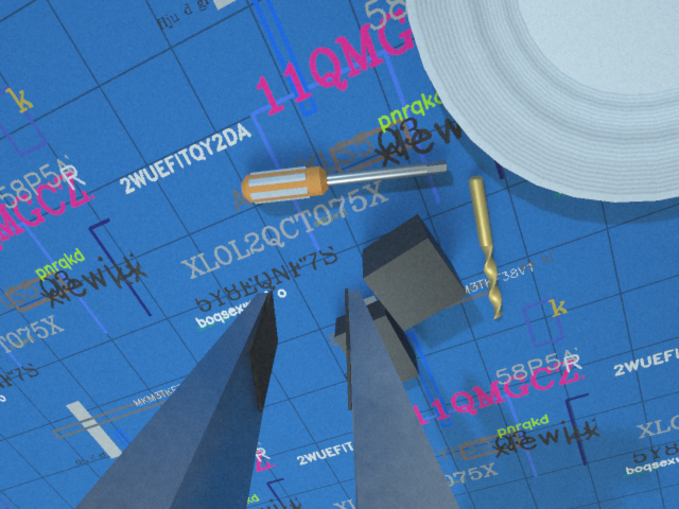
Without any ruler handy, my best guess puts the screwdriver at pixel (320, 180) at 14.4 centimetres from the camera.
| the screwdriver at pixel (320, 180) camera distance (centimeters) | 20.6 |
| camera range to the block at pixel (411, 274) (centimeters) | 19.9 |
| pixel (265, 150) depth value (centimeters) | 21.5 |
